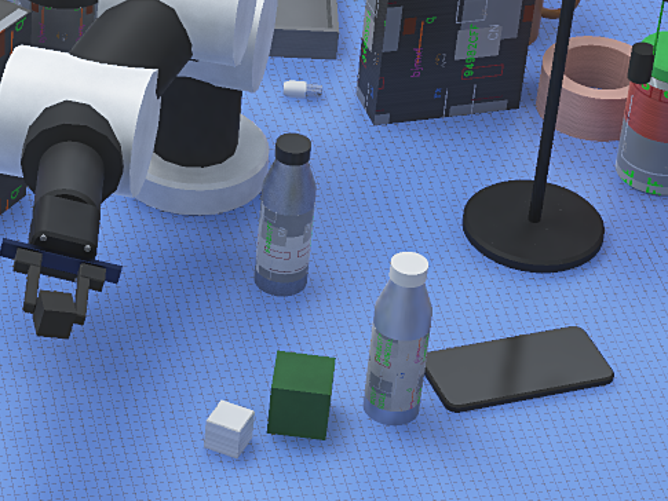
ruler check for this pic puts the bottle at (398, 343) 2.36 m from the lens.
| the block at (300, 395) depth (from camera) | 2.36 m |
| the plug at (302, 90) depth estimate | 2.77 m |
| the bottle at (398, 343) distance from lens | 2.36 m |
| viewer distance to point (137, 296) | 2.52 m |
